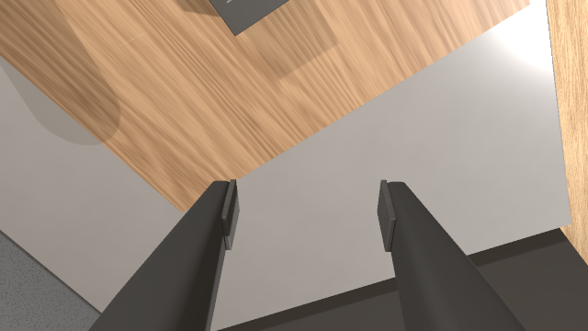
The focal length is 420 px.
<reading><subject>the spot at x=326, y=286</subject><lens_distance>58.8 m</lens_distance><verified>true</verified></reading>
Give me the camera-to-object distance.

58.8 m can't be right. It looks like about 58.8 centimetres.

